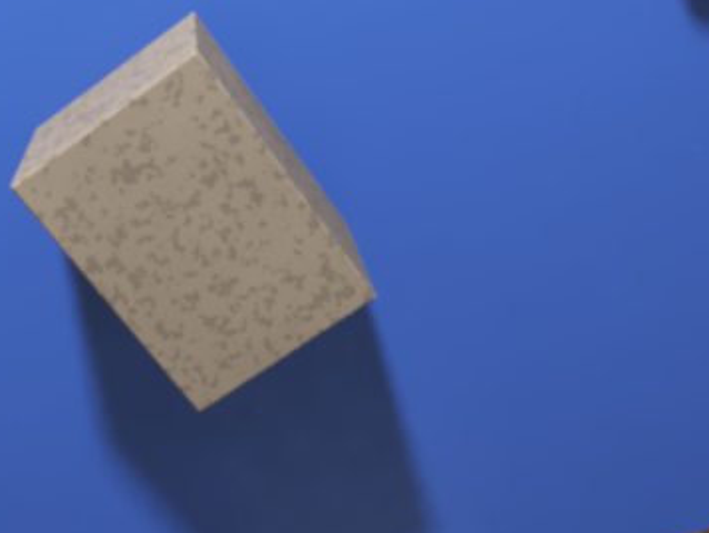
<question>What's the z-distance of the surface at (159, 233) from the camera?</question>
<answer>That's 32.6 centimetres.</answer>
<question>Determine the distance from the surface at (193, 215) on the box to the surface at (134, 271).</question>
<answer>About 2.5 centimetres apart.</answer>
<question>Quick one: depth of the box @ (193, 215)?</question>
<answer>Depth: 32.5 centimetres.</answer>
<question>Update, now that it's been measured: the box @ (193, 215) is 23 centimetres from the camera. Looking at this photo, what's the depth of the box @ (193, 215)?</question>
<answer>Using the given value, 23 centimetres.</answer>
